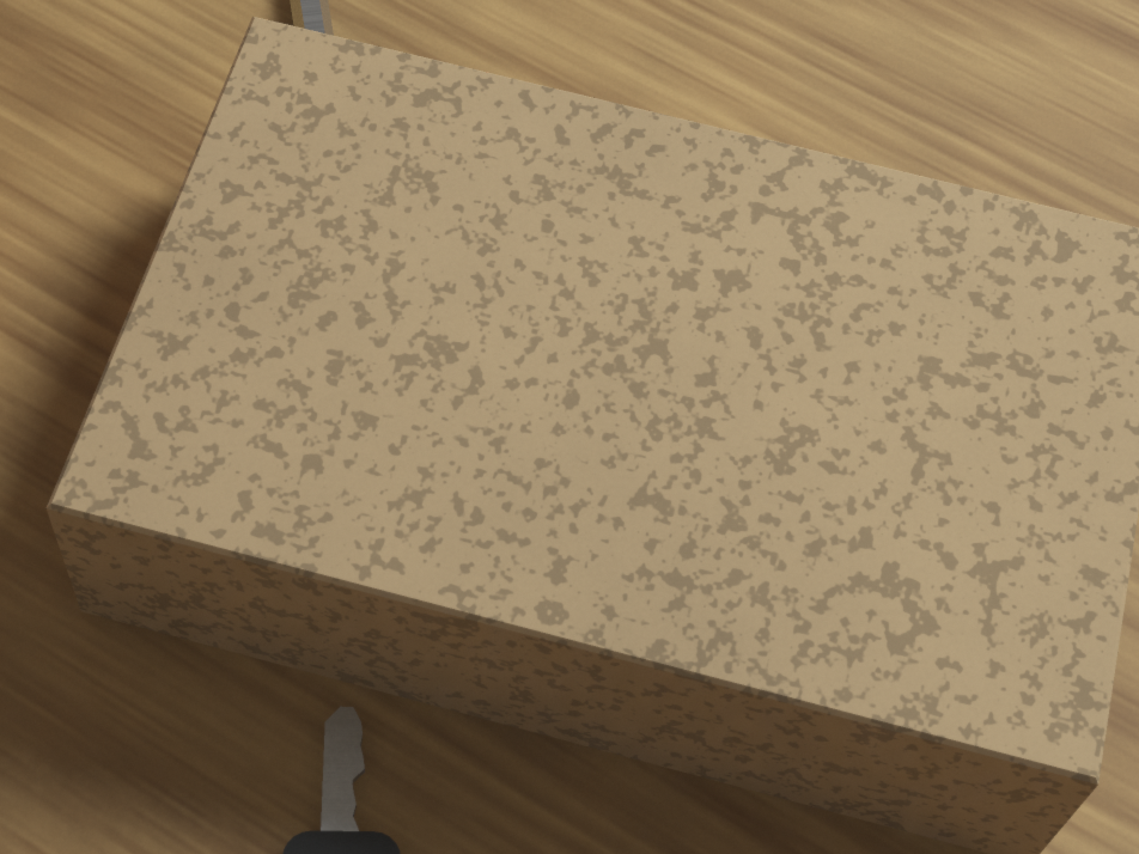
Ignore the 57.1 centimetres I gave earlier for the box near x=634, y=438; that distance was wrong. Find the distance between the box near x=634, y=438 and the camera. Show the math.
Real size ≈ 11.8 cm
Edge pixels: (550, 735), (702, 125)
Apparent size = √((702 − 550)² + (735 − 125)²) = 629 px
Focal length ≈ 2110 px
Depth = focal length × real size ÷ apparent size = 2110 × 11.8 ÷ 629 = 39.6 cm
